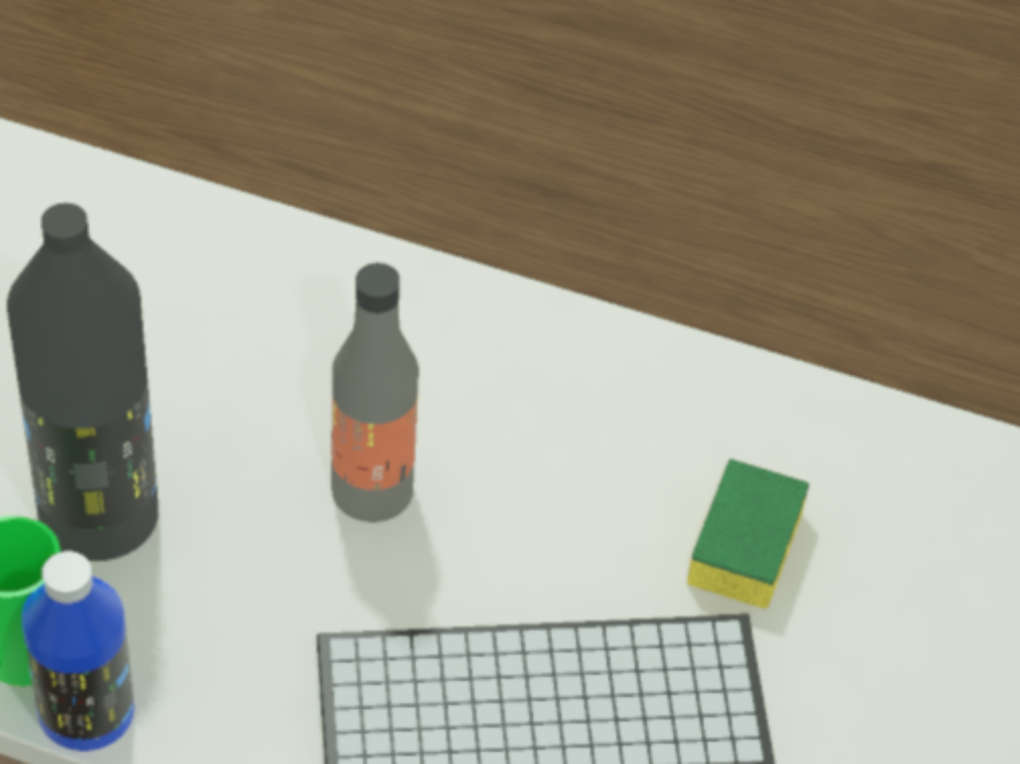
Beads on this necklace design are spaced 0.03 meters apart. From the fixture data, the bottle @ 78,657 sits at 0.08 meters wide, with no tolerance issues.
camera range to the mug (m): 2.2
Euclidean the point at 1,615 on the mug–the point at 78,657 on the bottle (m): 0.1
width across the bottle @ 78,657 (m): 0.08
